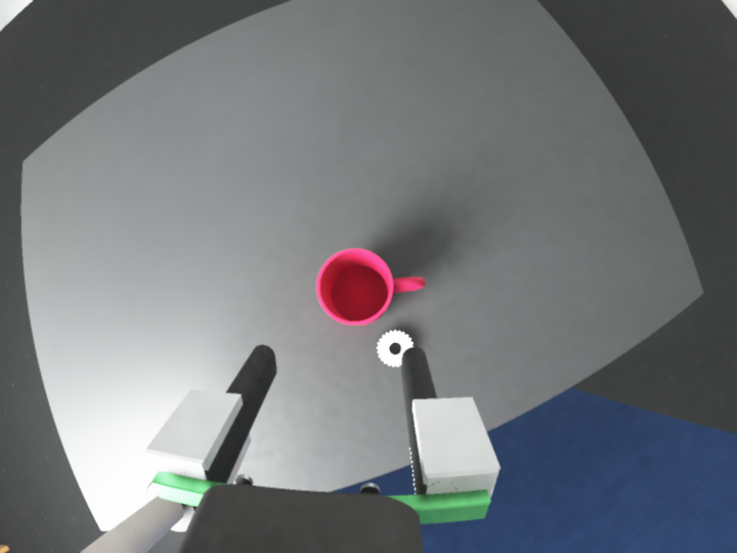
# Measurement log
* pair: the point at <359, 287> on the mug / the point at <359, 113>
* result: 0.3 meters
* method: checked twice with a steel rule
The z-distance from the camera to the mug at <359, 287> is 0.53 meters.
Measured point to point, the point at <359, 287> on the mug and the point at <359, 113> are 0.3 meters apart.
